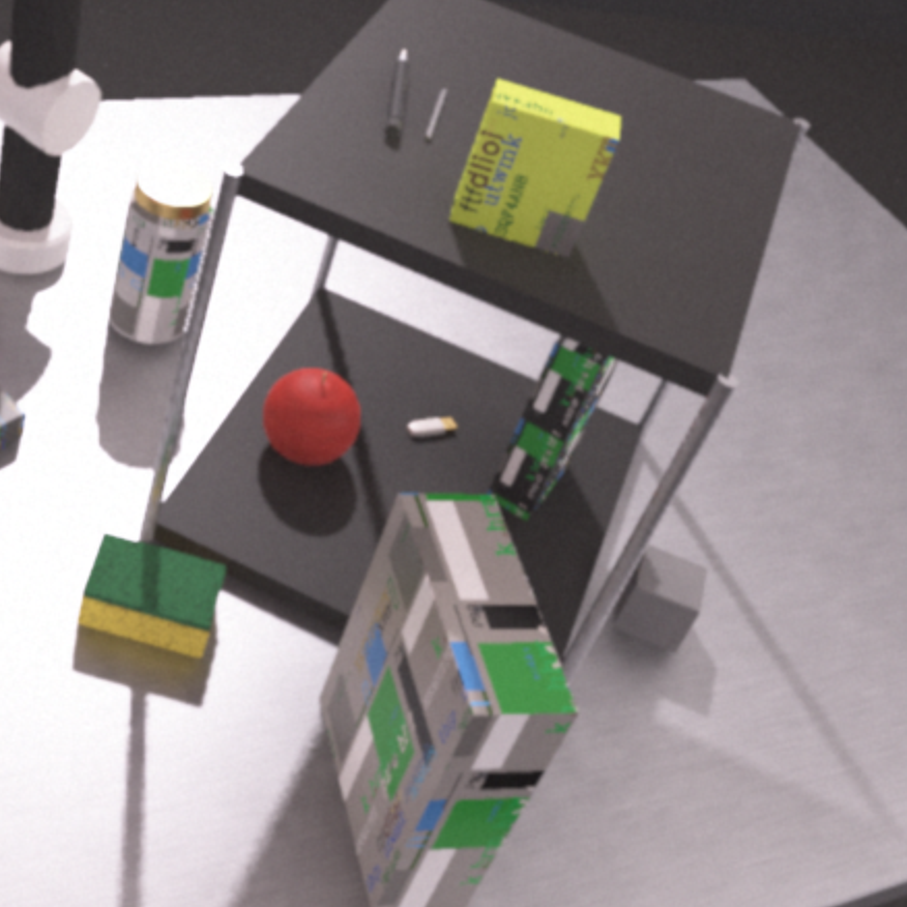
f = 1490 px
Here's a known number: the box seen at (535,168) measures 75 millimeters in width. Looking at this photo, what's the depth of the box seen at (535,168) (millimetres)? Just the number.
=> 863
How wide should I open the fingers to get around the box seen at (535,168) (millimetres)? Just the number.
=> 75
